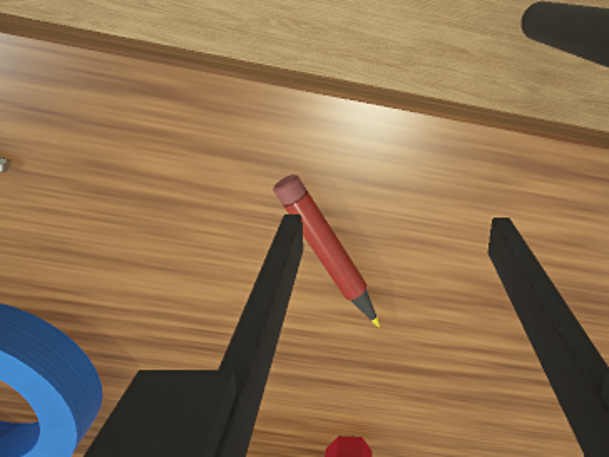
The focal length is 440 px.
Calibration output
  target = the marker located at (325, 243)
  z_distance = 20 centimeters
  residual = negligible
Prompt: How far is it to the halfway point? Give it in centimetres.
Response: 10 centimeters

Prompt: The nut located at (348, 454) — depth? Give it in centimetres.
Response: Approx. 27.2 centimeters

